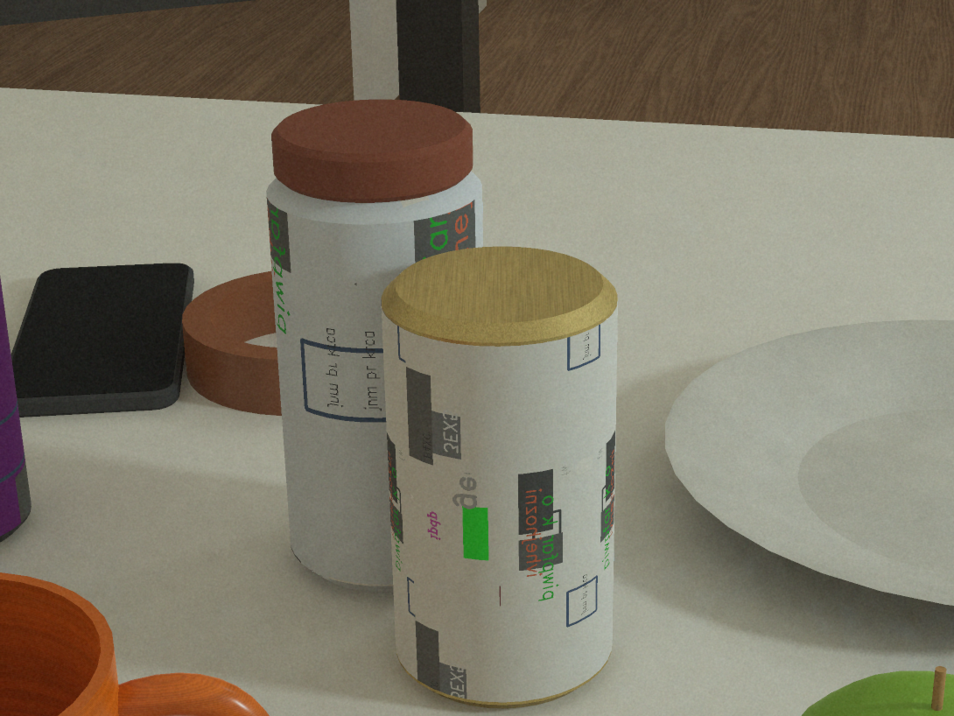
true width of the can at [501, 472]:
2.5 inches.
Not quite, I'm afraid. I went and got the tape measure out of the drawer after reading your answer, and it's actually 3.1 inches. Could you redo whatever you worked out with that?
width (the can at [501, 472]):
3.1 inches.
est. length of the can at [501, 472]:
6.4 inches.
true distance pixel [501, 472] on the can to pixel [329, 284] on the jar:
4.3 inches.
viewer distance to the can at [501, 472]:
24.1 inches.
